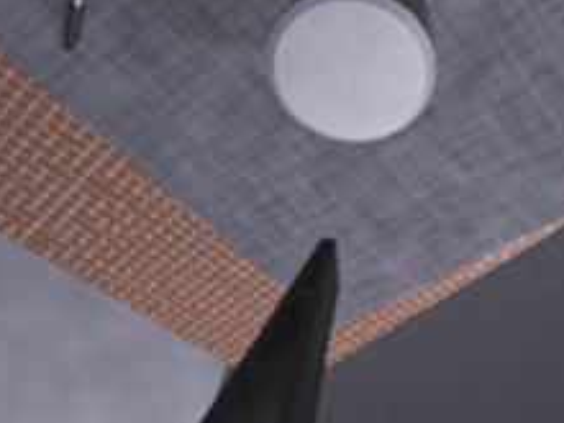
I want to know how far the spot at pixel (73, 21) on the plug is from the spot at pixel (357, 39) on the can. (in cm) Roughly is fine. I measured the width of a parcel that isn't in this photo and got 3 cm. approximately 21 cm
